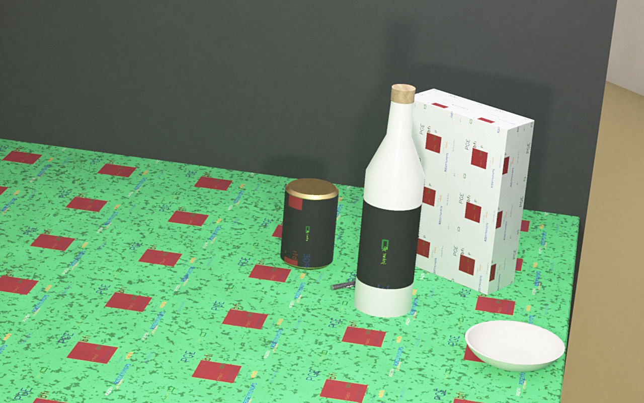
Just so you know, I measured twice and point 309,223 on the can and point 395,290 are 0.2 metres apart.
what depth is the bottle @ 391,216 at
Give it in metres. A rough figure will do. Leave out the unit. 2.4
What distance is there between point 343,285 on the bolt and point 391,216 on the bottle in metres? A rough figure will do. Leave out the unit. 0.2
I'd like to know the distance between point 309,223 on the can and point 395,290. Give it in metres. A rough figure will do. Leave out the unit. 0.2
